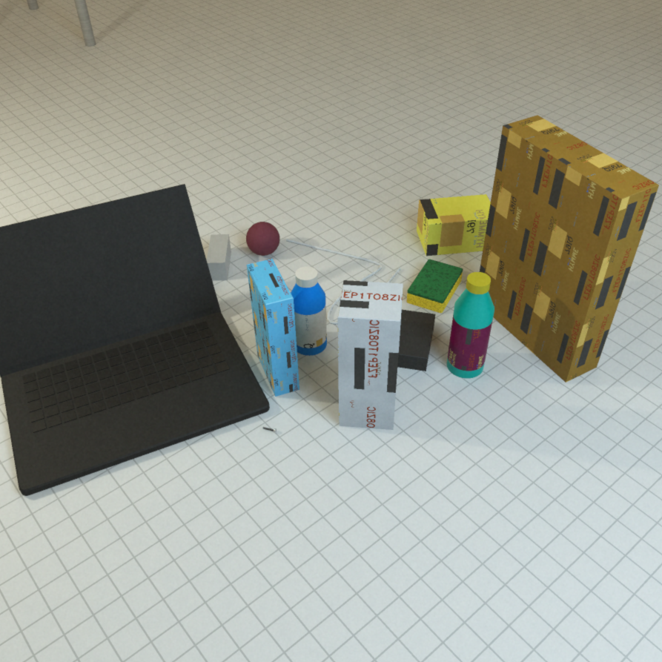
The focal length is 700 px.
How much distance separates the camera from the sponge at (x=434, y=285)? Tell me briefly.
Around 109.2 cm.

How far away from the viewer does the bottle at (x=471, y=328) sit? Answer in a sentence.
Its depth is about 91.7 cm.

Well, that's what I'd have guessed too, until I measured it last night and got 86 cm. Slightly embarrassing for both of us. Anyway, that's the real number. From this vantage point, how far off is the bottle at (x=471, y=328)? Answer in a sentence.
The depth is 86 cm.

